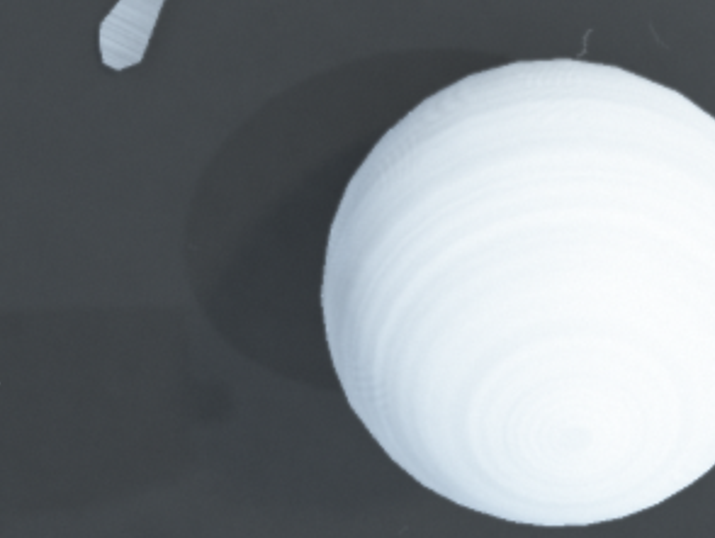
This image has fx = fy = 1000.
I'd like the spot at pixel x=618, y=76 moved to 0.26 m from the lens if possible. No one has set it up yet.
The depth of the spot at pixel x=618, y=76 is 0.13 m.
